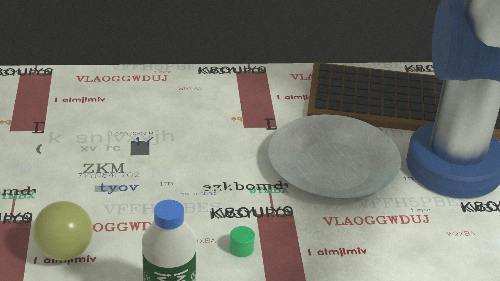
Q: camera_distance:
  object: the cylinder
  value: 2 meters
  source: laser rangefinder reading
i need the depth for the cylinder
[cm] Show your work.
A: Depth ≈ 200.0 cm (given)
Answer: 200.0 cm
